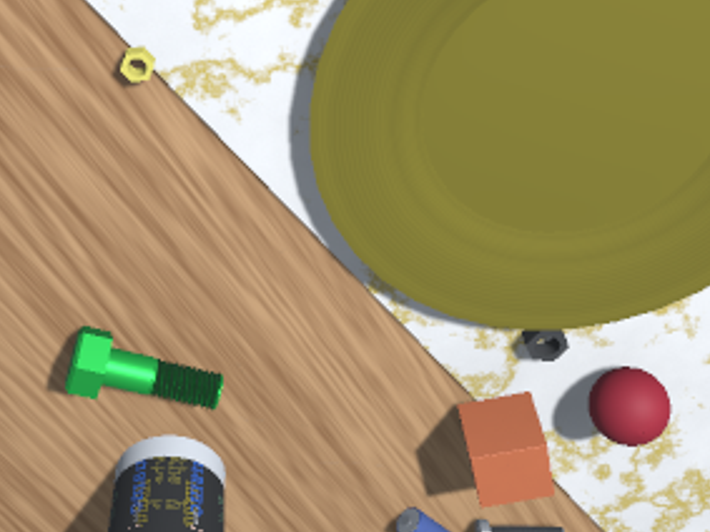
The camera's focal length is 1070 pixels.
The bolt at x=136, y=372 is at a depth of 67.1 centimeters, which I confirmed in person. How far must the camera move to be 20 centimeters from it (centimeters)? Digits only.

47.1

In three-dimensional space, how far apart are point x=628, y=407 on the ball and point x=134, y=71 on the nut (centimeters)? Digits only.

37.2

